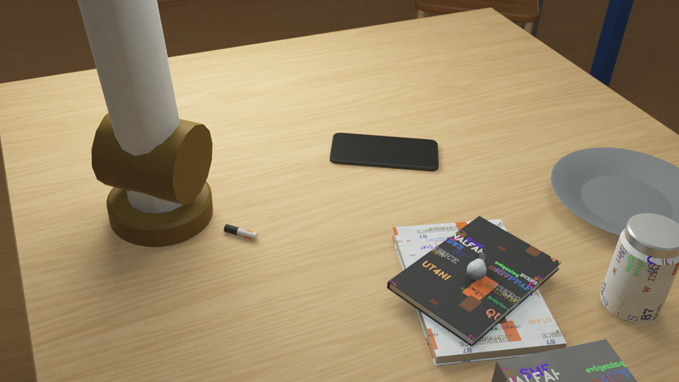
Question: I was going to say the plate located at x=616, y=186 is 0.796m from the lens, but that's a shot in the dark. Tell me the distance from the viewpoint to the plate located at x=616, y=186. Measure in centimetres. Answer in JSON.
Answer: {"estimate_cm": 104.9}

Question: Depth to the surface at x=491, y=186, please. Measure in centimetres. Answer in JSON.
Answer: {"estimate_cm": 104.4}

